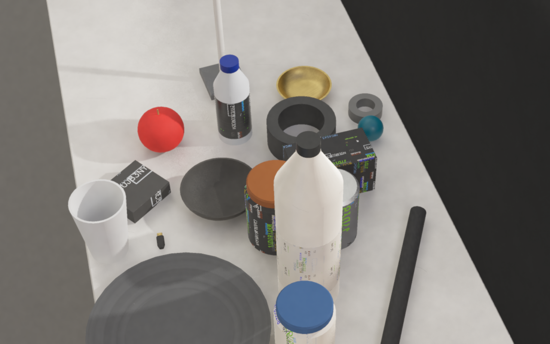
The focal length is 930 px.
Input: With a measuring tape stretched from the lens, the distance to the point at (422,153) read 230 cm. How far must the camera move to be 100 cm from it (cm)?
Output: 130 cm
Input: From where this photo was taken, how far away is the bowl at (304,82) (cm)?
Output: about 159.1 cm
